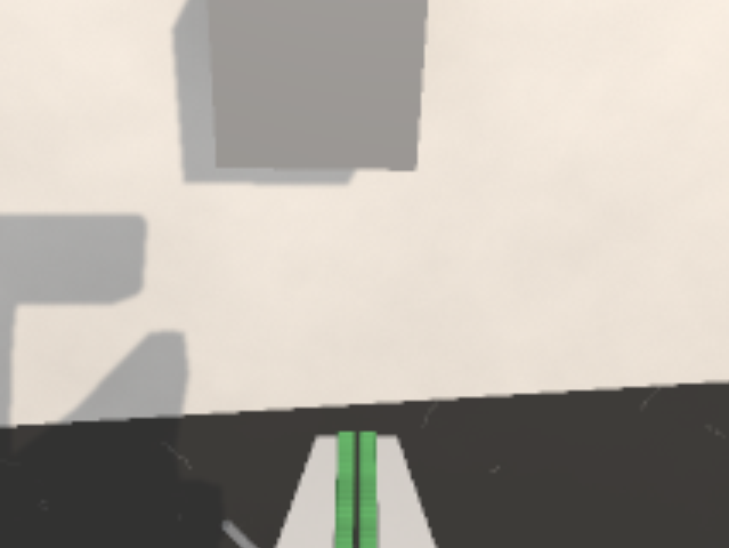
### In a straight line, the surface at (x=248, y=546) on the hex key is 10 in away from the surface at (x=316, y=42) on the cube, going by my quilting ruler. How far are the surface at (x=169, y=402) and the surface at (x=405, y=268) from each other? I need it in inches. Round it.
4 in

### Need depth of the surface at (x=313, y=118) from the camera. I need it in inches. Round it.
9 in

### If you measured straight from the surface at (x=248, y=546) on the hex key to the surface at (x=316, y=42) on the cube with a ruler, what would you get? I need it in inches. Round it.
10 in

